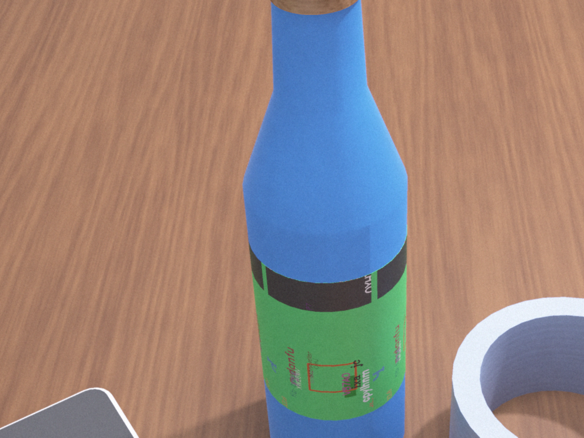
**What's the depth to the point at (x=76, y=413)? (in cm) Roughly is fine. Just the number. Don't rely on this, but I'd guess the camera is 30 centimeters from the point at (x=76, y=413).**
49

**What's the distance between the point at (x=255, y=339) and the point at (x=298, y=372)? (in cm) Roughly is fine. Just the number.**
11

